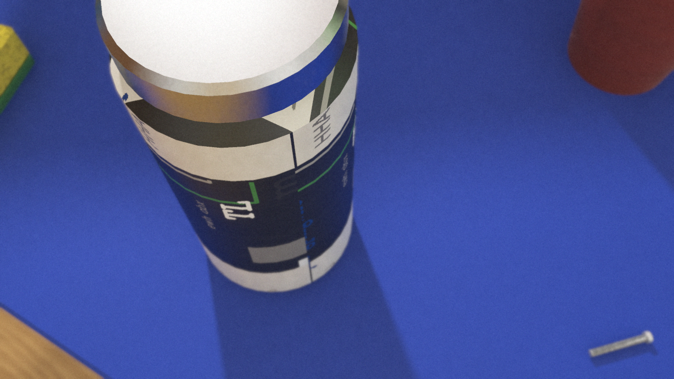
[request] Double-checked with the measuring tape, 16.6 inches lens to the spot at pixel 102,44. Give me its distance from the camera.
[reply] 16.6 inches.
